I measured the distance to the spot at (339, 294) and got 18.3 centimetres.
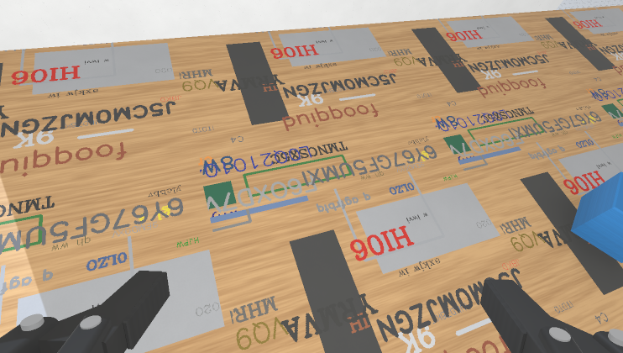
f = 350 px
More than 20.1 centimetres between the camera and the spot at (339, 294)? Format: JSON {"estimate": false}
